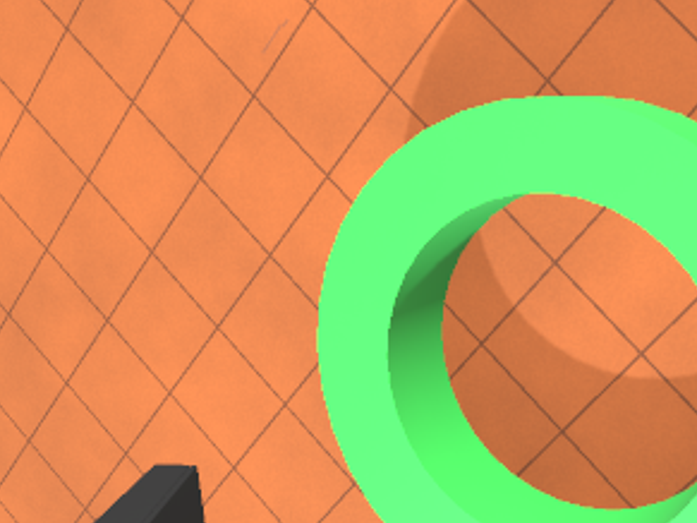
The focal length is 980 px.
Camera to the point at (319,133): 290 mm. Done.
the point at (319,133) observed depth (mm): 290
